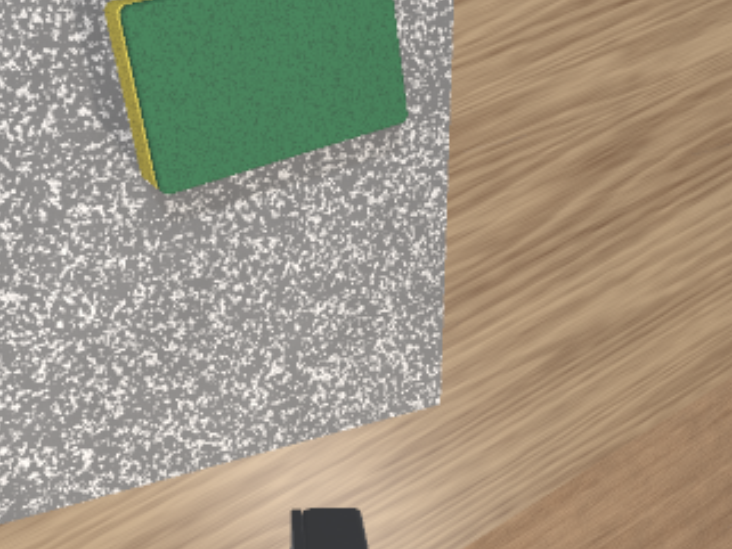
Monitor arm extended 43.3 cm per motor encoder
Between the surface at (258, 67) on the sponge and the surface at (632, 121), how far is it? ~22.9 cm.
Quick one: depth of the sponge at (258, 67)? ~33.6 cm.
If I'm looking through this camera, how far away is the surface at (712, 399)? ~197.1 cm.
